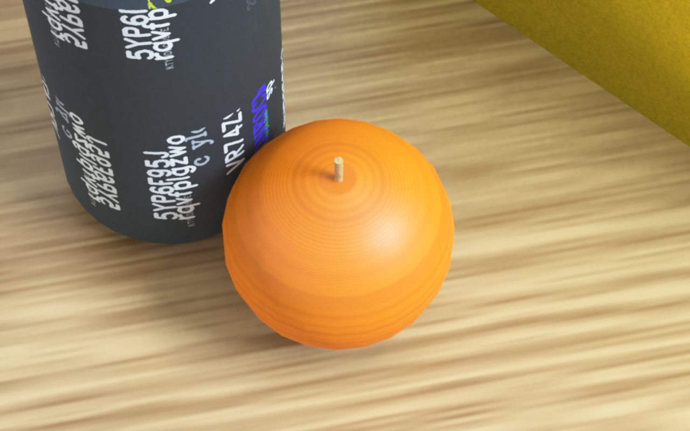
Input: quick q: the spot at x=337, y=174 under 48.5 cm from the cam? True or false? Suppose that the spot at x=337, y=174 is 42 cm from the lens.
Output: true
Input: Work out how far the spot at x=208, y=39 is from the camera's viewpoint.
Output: 39.8 cm
